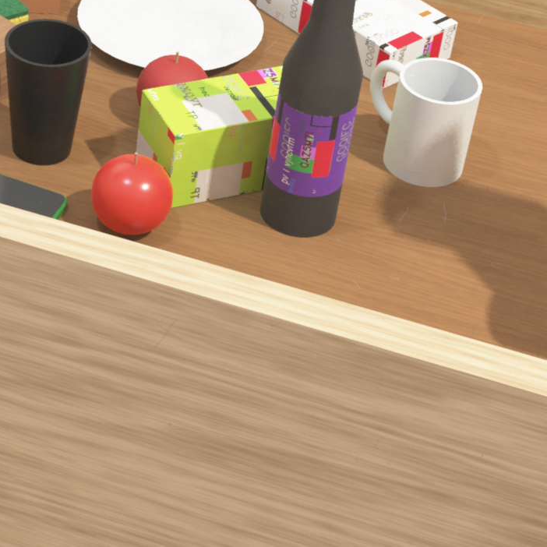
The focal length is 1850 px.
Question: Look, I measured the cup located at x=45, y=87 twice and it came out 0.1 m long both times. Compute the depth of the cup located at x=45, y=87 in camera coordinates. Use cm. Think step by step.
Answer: Real size ≈ 10.0 cm (your figure)
Edges: (48, 19), (48, 164)
Size in pixels = 164 − 19 = 145 px
Depth = focal length × real size ÷ size in pixels = 1850 × 10.0 ÷ 145 = 127.6 cm
